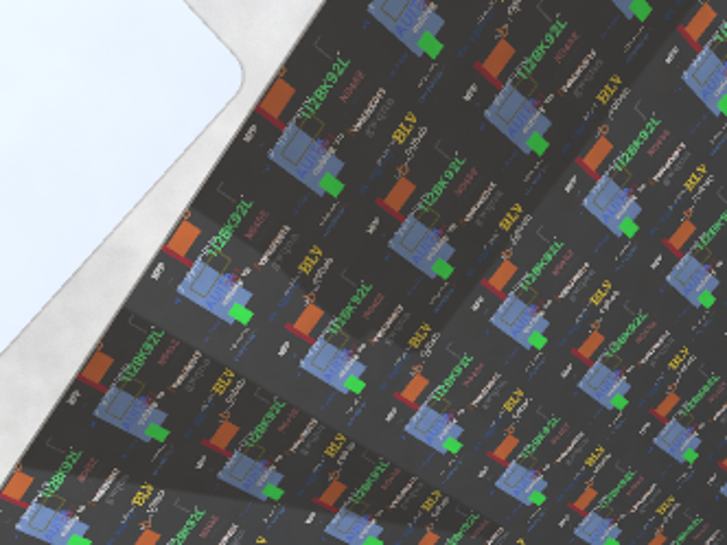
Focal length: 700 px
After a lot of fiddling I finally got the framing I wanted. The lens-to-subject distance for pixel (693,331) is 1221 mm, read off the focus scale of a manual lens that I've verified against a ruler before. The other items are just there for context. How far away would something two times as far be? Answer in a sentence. It works out to 2442 mm.
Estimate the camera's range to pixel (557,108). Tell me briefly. 1024 mm.
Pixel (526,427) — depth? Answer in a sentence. The camera is 1165 mm from pixel (526,427).
